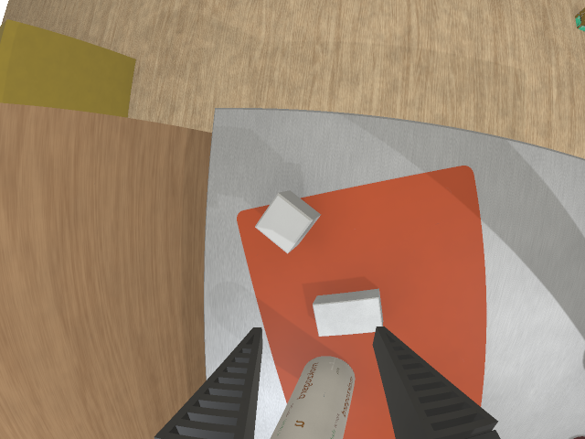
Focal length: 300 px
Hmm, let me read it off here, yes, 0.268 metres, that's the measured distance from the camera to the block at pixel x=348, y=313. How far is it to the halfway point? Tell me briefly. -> That would be 0.134 metres.
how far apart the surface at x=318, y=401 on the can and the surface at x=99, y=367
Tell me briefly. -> I get 0.49 metres.
